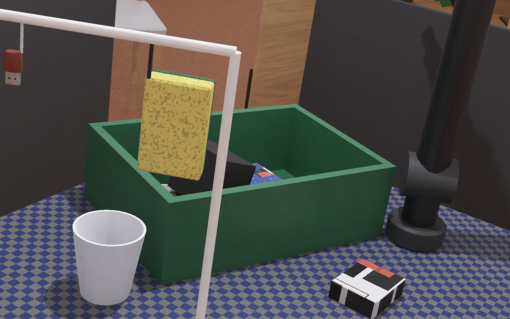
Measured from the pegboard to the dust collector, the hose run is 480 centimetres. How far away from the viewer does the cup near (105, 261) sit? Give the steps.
Physical size ≈ 11.6 cm
Endpoints: (107, 210), (117, 303)
Size in the image = sqrt((117 - 107)^2 + (303 - 210)^2) = 94 px
Focal length ≈ 800 px
Distance = focal length * physical size / size in the image = 800 * 11.6 / 94 = 98.7 cm
